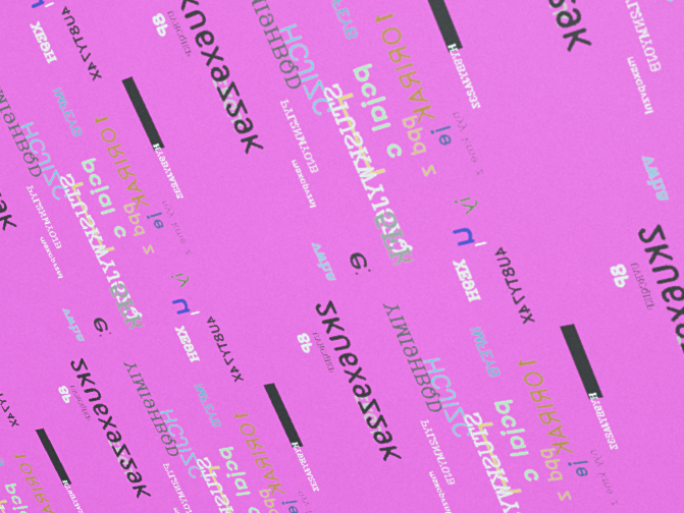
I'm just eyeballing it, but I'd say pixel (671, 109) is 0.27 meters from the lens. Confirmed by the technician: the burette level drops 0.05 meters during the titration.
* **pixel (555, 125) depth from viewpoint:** 0.237 meters
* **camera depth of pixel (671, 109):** 0.227 meters
